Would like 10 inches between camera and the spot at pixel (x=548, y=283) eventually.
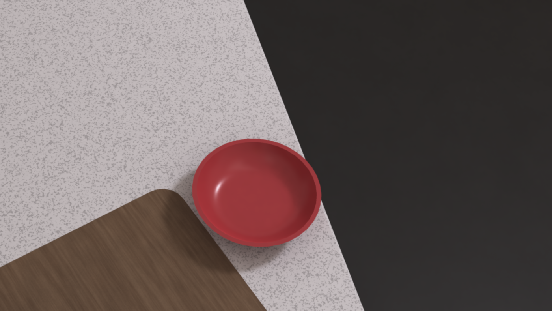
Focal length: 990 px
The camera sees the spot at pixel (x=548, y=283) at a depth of 56 inches.
